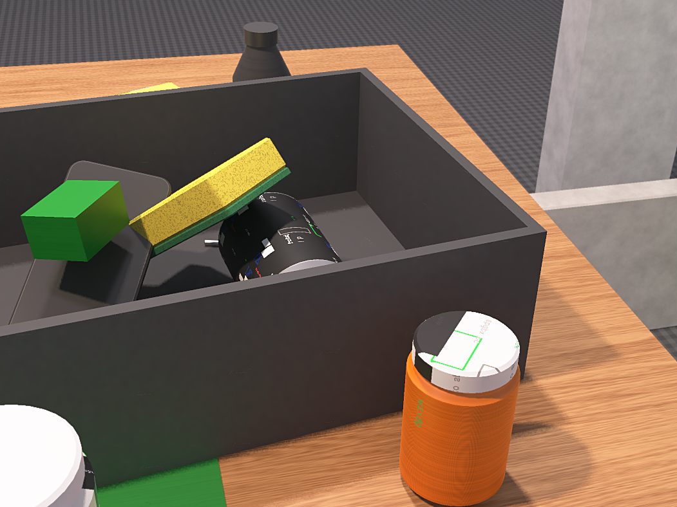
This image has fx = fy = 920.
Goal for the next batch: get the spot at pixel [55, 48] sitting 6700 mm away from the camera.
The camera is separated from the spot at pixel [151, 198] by 683 mm.
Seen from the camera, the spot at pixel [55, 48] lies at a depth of 3696 mm.
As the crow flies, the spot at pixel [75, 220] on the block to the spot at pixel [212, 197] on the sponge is 87 mm.
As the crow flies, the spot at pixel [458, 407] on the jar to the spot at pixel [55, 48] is 3533 mm.
